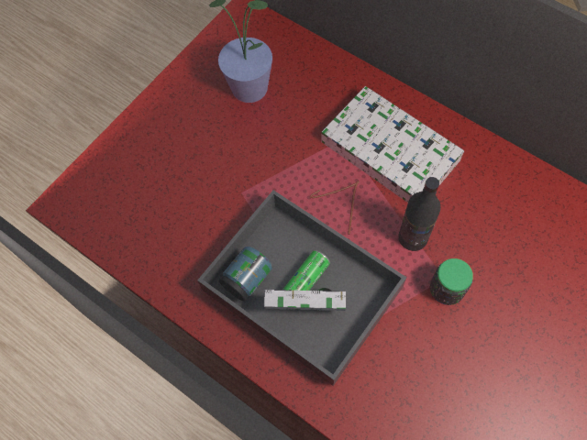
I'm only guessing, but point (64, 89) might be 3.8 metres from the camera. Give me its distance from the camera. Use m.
2.79

